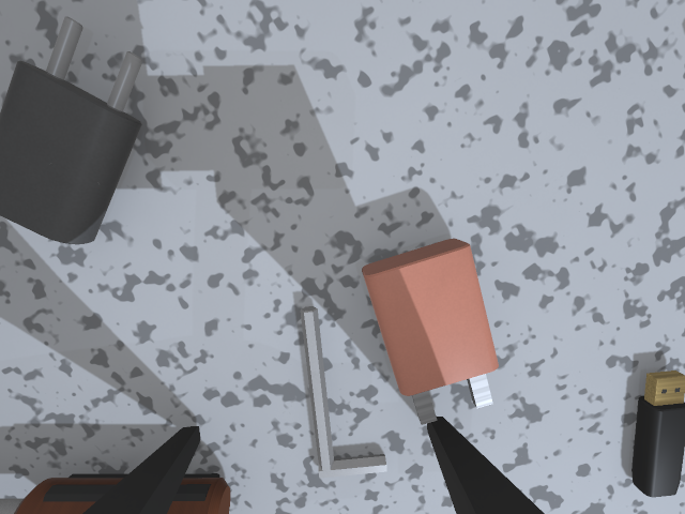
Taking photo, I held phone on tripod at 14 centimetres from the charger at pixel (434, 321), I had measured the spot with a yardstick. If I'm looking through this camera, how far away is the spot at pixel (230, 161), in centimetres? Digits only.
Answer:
14.6
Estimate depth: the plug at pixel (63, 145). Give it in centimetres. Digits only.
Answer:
12.2
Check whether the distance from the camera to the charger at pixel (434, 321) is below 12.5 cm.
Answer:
no
